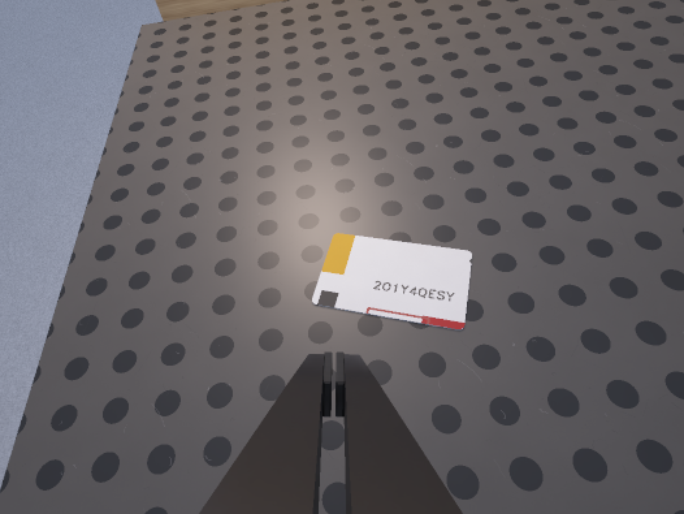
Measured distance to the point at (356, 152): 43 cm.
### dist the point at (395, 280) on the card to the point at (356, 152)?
14.9 cm

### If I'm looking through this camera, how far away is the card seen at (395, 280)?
The camera is 33.9 cm from the card seen at (395, 280).

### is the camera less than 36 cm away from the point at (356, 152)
Nope.

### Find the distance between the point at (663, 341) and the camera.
Depth: 29.5 cm.

